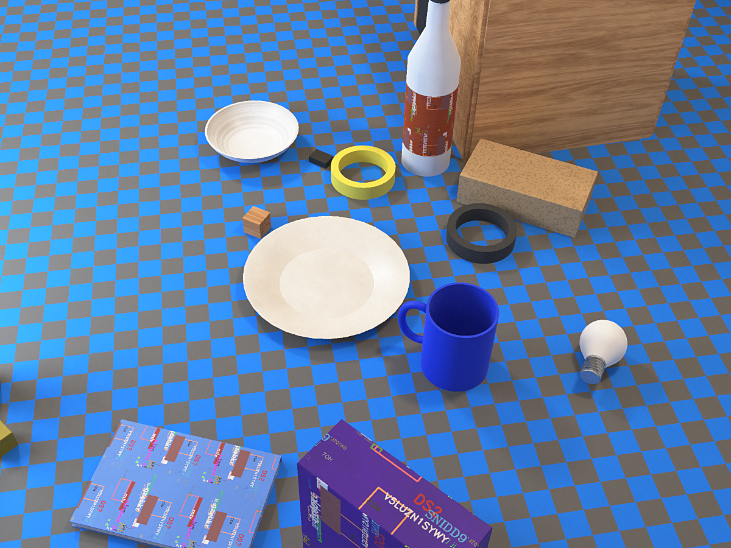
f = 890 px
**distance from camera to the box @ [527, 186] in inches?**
50.7

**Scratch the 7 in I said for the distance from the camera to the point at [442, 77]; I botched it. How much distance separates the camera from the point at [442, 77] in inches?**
49.1

